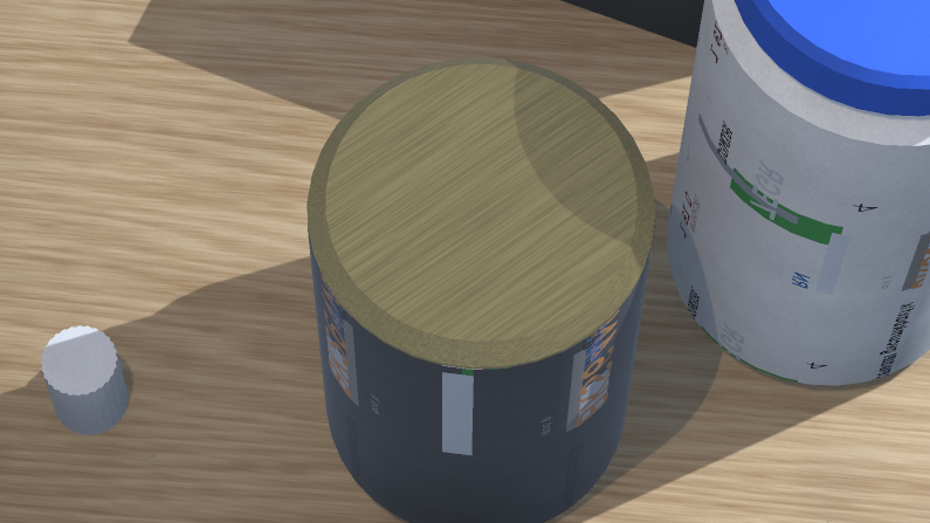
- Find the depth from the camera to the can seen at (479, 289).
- Approx. 543mm
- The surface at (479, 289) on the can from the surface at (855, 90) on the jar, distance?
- Approx. 88mm
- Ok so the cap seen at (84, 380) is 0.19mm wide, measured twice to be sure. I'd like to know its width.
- Roughly 18mm. The 0.19mm figure must have the wrong number or unit.
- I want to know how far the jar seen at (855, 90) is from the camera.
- Approx. 528mm
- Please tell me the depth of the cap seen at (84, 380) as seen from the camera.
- Approx. 625mm
